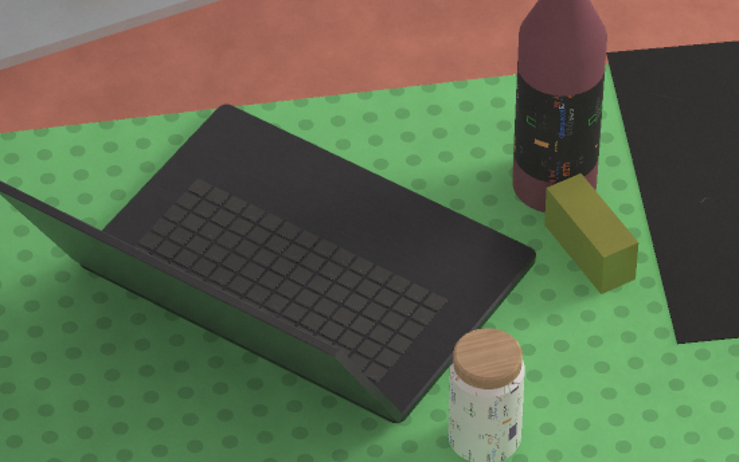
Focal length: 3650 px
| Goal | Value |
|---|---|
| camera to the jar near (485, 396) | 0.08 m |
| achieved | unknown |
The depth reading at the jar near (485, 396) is 2.98 m.
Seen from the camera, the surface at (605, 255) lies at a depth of 3.14 m.
